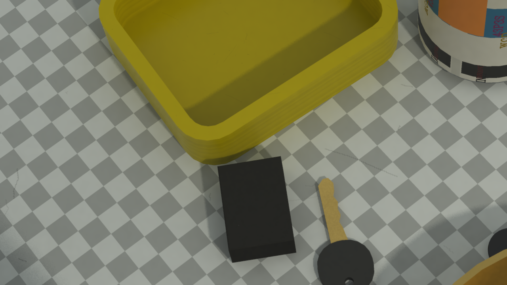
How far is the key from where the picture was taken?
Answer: approximately 594 millimetres
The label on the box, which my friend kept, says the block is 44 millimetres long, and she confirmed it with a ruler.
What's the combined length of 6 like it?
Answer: 264 millimetres
